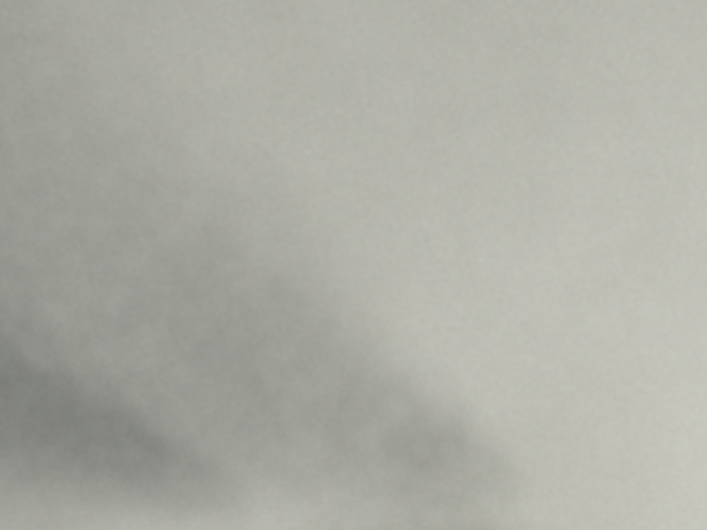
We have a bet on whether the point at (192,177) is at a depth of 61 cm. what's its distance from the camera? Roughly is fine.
16 cm
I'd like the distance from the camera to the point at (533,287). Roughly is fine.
15 cm
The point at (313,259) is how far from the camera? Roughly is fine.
16 cm
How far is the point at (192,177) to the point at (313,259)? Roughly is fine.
4 cm
